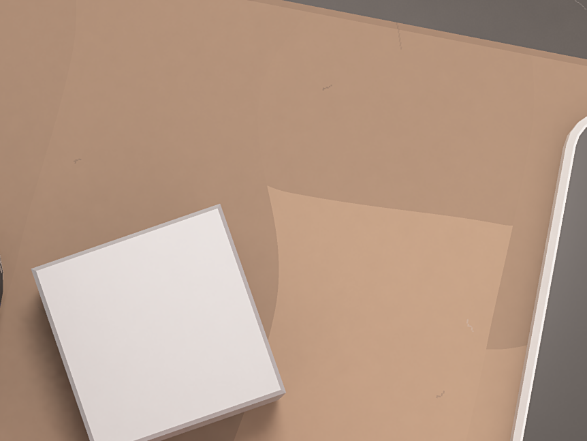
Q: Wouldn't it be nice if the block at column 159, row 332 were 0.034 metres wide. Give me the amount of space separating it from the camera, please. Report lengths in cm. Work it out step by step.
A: Real size ≈ 4.3 cm
Edges: (64, 365), (253, 300)
Apparent size = sqrt((253 - 64)^2 + (365 - 300)^2) = 200 px
Focal length ≈ 2460 px
Depth = focal length * real size / apparent size = 2460 * 4.3 / 200 = 52.9 cm
